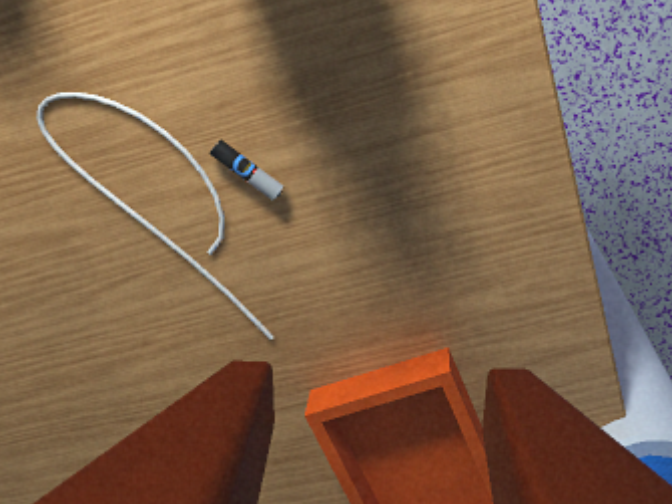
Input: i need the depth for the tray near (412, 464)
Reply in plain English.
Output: The camera is separated from the tray near (412, 464) by 47.2 cm.
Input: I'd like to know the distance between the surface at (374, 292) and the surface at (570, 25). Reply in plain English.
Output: From the surface at (374, 292) to the surface at (570, 25) it is 65.7 cm.
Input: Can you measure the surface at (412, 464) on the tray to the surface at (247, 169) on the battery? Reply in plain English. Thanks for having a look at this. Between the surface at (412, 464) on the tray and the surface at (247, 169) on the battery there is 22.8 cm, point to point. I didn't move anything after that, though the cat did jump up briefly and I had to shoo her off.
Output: The vector from the surface at (412, 464) on the tray to the surface at (247, 169) on the battery has a length of 22.8 cm.
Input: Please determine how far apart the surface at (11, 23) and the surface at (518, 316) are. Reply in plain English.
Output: Measured point to point, the surface at (11, 23) and the surface at (518, 316) are 33.1 cm apart.
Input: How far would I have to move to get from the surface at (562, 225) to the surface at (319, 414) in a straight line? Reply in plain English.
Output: Going straight from the surface at (562, 225) to the surface at (319, 414) covers 18.5 cm.
